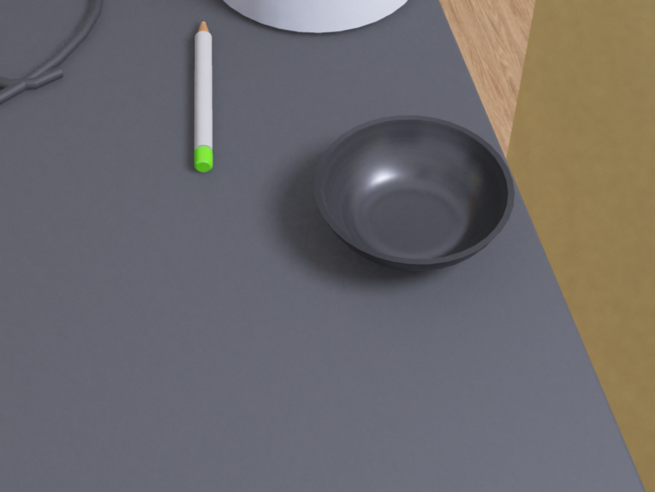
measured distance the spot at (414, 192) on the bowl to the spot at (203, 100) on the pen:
4.7 inches.
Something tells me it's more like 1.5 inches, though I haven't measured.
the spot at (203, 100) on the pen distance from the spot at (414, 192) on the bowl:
4.7 inches.
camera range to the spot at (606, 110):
45.3 inches.
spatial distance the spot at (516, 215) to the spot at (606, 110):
20.5 inches.
